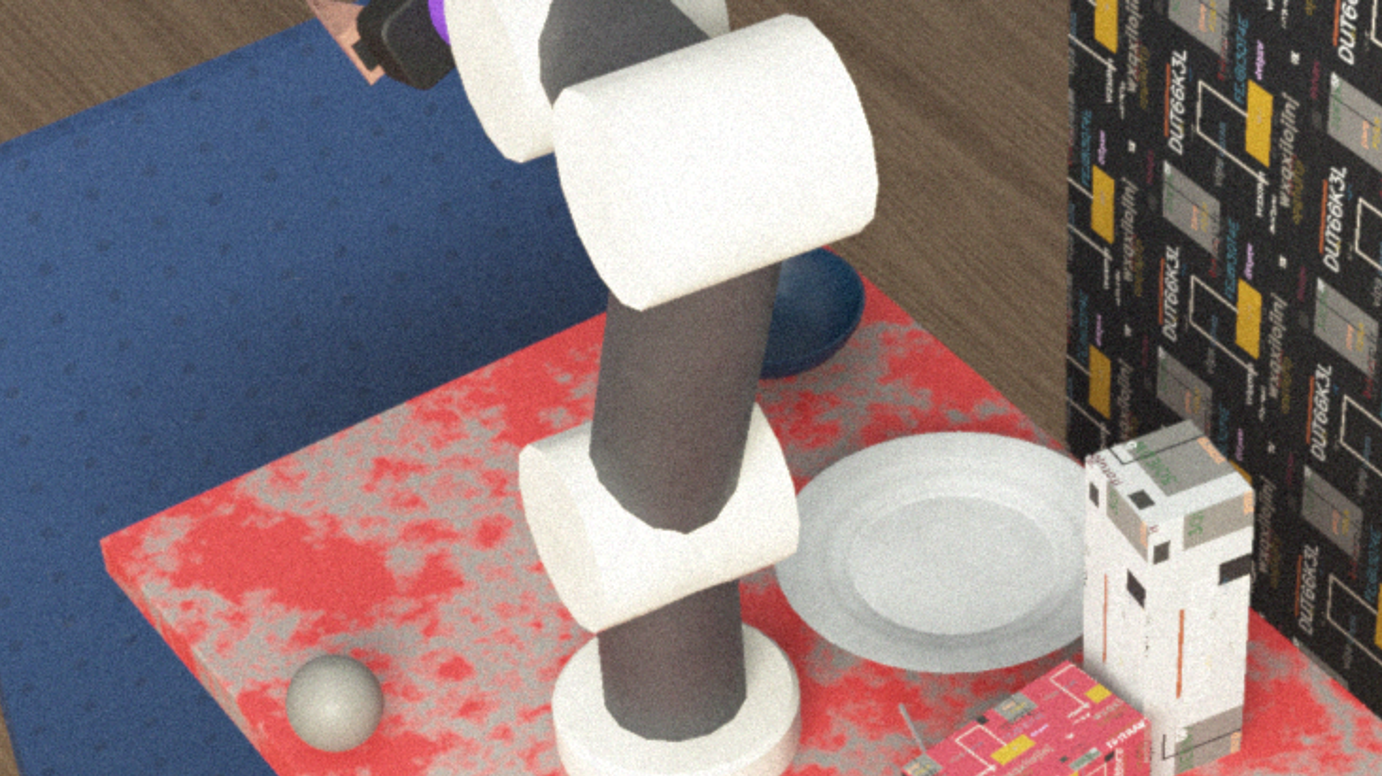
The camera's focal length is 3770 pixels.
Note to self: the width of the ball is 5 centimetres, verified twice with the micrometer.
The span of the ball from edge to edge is 5 centimetres.
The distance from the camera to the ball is 196 centimetres.
